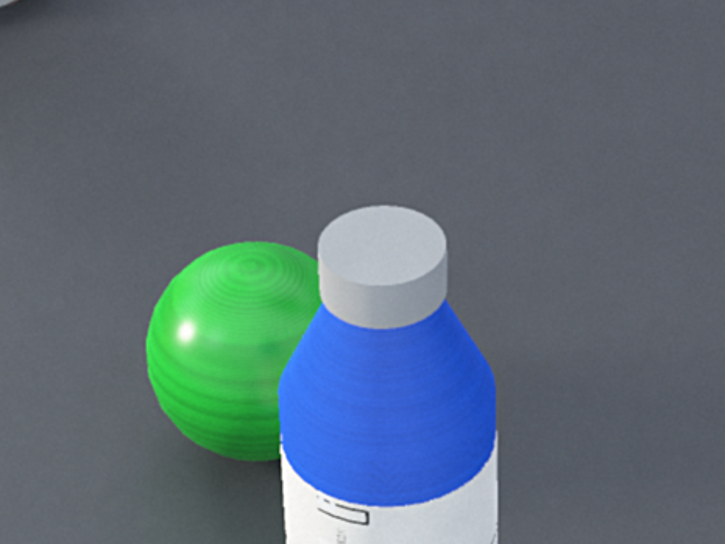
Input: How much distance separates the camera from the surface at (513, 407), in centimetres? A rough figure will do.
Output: 102 centimetres
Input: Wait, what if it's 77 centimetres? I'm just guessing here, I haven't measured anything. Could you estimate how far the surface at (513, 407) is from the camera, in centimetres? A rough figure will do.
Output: 102 centimetres
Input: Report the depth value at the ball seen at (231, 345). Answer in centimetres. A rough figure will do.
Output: 97 centimetres
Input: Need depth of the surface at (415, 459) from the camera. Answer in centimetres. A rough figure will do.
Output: 85 centimetres
